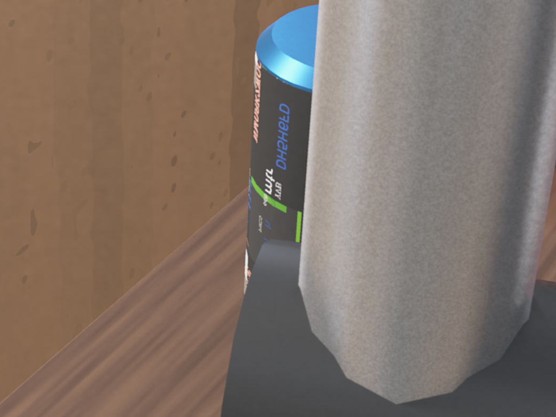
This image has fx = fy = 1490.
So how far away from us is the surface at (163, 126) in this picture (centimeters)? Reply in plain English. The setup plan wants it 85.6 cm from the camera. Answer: 114.3 cm, roughly.
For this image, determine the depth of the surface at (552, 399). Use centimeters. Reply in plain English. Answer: Roughly 30.4 cm.
